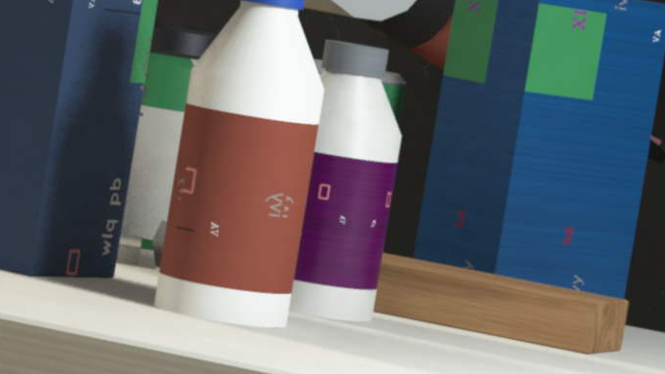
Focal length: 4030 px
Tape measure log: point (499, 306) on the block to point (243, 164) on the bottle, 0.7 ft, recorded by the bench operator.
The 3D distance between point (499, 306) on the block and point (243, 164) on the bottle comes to 0.7 ft.
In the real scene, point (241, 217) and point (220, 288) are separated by 0.1 ft, point to point.
